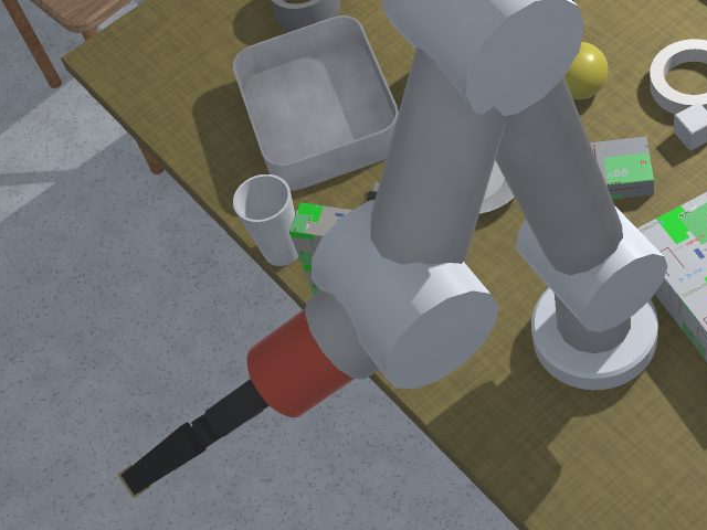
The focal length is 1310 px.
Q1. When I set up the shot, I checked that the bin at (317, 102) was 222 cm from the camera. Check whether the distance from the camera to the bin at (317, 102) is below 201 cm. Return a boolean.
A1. false

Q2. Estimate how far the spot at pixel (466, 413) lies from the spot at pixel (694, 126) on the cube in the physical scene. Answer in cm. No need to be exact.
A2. 58 cm

